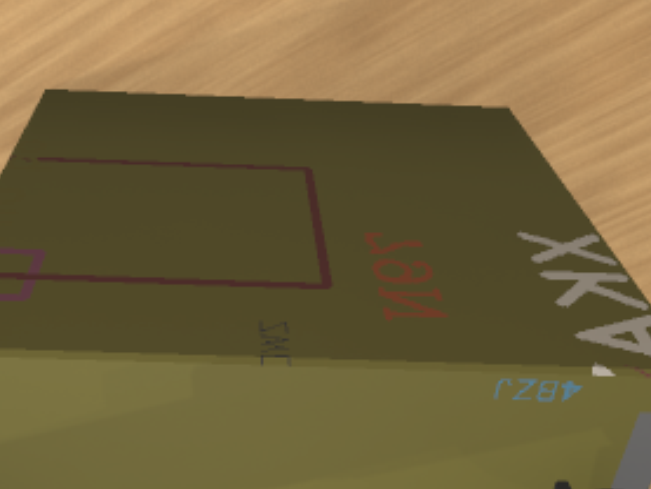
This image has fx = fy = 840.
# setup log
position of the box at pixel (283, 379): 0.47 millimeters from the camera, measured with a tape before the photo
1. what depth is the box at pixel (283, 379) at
It looks closer to 116 millimeters, so I'd double-check that 0.47 millimeters.
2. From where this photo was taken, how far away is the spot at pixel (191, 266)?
132 millimeters.
